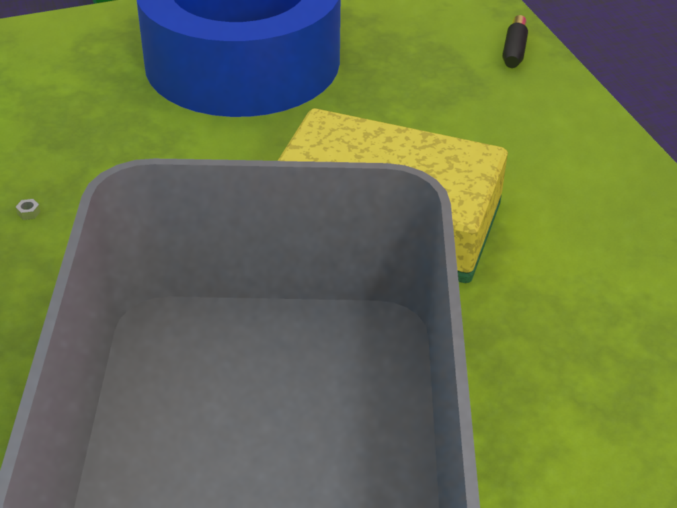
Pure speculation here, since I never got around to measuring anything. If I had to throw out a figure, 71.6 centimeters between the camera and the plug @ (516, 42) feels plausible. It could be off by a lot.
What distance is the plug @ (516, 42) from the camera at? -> approx. 64.7 centimeters
